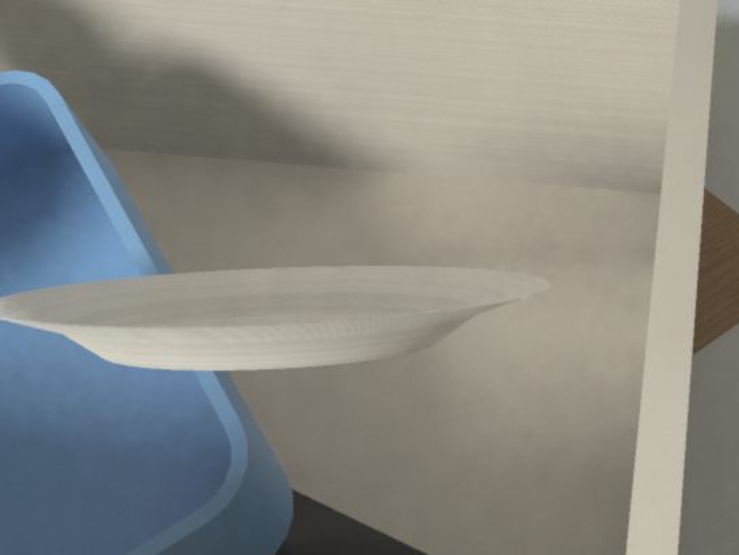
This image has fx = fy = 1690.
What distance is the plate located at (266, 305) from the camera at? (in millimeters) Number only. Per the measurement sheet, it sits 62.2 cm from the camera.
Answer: 622
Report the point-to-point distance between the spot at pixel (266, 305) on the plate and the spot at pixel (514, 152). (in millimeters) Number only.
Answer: 221
